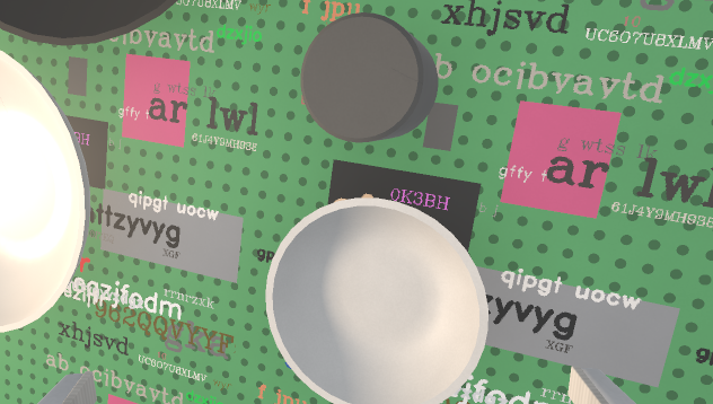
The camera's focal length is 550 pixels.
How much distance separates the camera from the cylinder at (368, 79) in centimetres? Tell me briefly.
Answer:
I'd say 17.8 centimetres.
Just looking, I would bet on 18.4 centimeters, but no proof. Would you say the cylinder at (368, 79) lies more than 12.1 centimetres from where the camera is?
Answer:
yes
